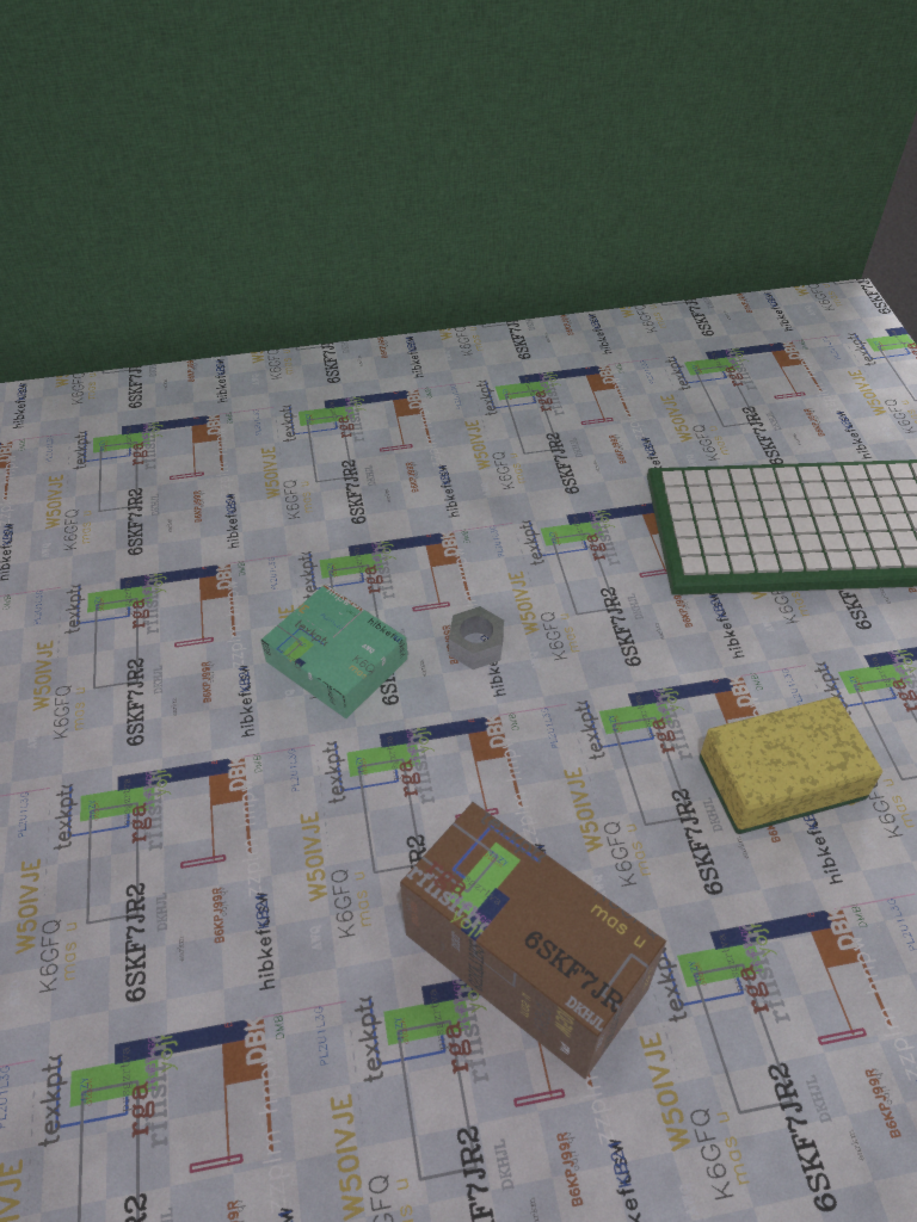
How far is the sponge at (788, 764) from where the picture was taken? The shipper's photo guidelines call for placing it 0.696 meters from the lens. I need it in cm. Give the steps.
Real span ≈ 7.0 cm
Endpoints: (776, 711), (804, 816)
Apparent span = √((804 - 776)² + (816 - 711)²) = 109 px
Focal length ≈ 1080 px
Depth = focal length · real span / apparent span = 1080 · 7.0 / 109 = 69.4 cm
